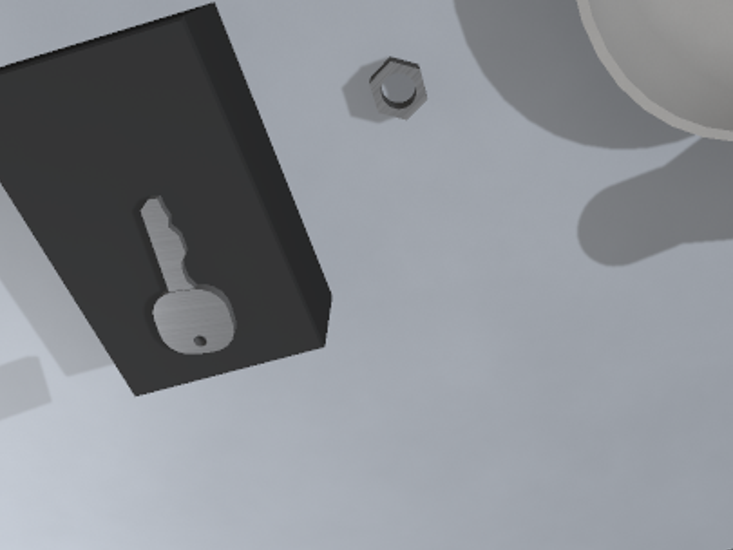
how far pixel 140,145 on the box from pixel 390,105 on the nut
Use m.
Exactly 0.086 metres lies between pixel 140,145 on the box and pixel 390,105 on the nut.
It comes to 0.086 metres.
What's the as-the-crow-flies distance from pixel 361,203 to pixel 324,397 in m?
0.101 metres
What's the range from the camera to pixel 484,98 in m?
0.246 metres.
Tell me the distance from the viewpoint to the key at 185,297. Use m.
The depth is 0.238 metres.
